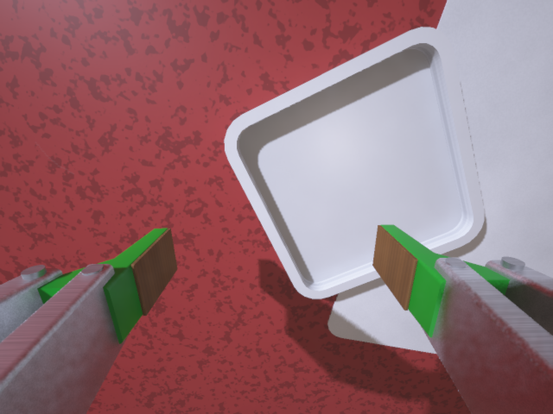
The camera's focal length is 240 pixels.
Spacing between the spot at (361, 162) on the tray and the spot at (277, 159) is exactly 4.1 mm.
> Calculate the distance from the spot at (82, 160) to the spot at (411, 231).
17.3 cm
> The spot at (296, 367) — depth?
16.6 cm
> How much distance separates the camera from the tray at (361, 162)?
11.7 cm
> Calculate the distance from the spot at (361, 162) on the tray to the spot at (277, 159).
I think there's been a mix-up: it looks like 4.1 cm, not 4.1 mm.
